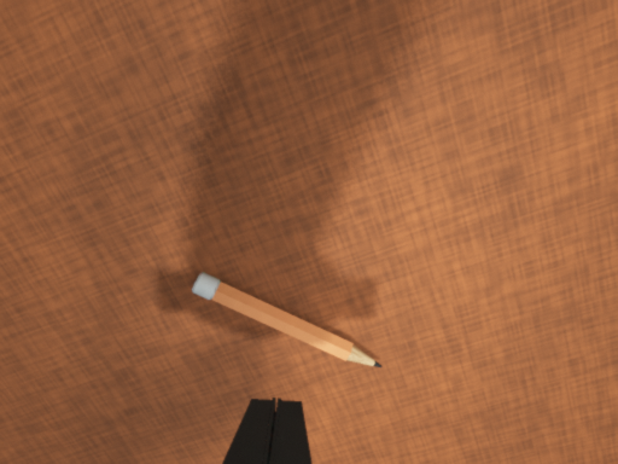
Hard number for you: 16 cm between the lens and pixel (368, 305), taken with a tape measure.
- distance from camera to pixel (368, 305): 16 cm
